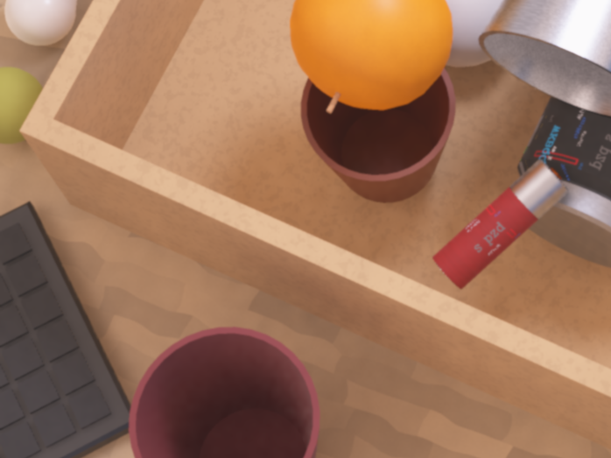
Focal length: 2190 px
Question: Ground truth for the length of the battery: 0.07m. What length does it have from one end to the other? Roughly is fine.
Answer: 0.07m

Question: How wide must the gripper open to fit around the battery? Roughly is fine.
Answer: about 0.02m

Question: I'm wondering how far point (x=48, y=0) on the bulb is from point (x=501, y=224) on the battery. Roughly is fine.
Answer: about 0.27m

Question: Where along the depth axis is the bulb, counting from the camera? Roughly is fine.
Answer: about 1.11m

